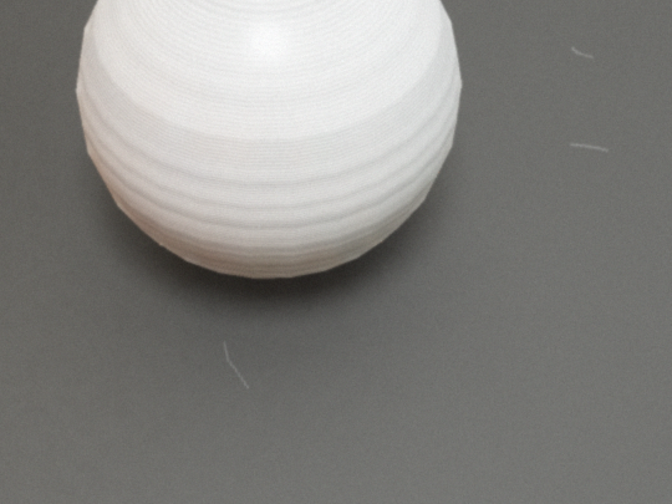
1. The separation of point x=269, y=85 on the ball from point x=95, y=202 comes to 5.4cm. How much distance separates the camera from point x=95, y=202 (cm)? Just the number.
19.7
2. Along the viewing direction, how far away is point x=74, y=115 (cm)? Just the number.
20.9
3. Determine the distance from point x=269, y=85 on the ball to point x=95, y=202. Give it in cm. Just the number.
5.4
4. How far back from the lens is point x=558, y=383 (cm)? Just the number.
17.8
